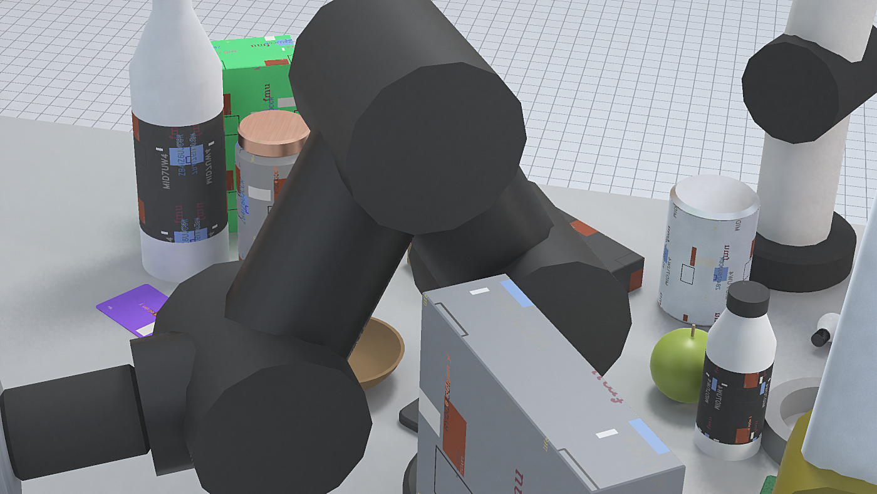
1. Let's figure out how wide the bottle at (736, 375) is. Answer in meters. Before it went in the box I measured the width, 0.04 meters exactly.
0.04 meters
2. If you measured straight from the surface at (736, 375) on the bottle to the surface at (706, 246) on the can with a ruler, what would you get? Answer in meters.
It comes to 0.14 meters.
